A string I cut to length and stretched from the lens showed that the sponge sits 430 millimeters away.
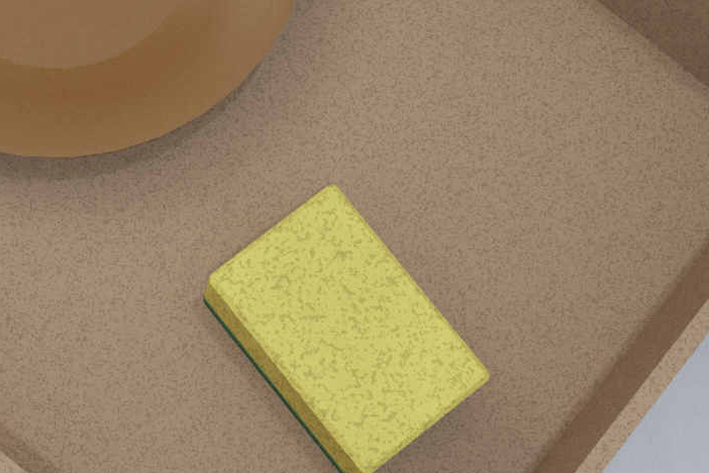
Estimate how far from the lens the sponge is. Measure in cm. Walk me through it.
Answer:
Distance = 43.0 cm (your figure)
So the depth is 43.0 cm.
